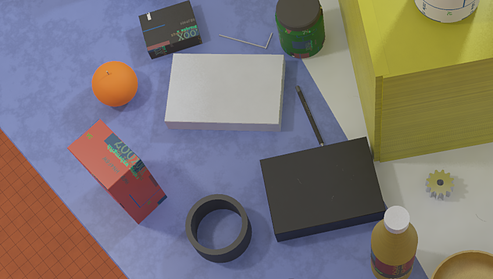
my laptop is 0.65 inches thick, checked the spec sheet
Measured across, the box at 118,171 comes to 2.5 inches.
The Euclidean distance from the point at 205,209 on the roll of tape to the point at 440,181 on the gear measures 13.9 inches.
